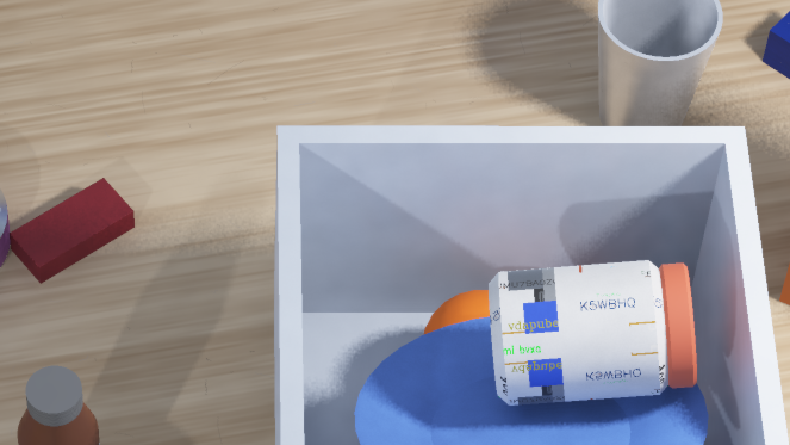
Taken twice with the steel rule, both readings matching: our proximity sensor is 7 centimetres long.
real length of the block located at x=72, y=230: 7 centimetres.
